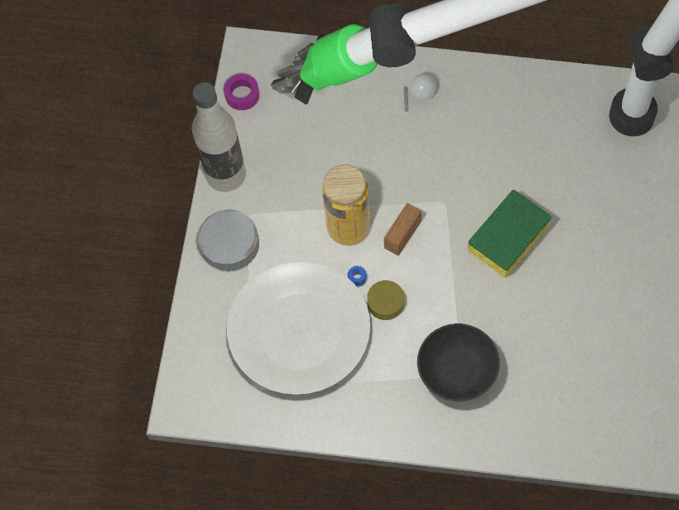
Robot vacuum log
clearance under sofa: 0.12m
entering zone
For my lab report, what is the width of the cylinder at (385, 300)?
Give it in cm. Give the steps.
Depth ≈ 189.6 cm
Edge pixels: (367, 300), (403, 300)
Size in the image = 403 − 367 = 36 px
Focal length ≈ 1350 px
Actual size = depth × size in the image / focal length = 189.6 × 36 / 1350 = 5.1 cm
